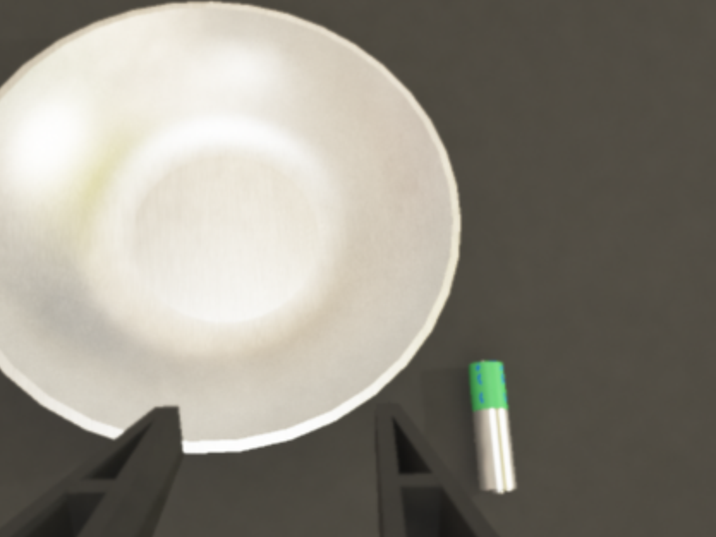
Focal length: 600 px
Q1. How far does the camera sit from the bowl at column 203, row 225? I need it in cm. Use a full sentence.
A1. Measured from the camera, the bowl at column 203, row 225 is 26 cm away.

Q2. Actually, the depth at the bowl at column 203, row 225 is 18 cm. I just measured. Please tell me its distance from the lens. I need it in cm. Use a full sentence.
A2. The depth of the bowl at column 203, row 225 is 18 cm.

